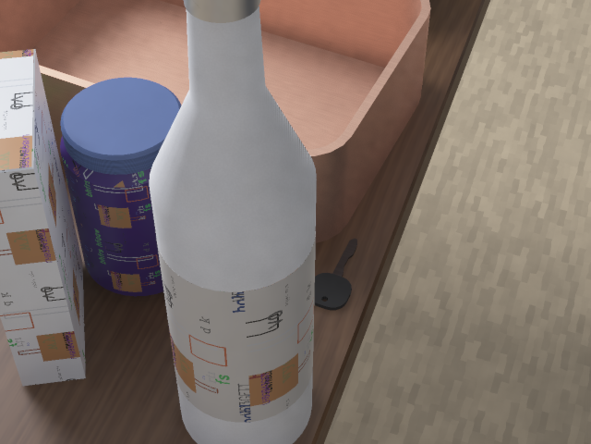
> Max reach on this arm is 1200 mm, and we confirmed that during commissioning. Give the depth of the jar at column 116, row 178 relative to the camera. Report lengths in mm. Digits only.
611
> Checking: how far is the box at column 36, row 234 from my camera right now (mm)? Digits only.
553
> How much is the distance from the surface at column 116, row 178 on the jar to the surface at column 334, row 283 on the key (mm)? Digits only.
162
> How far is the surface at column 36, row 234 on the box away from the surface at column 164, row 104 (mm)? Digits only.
119
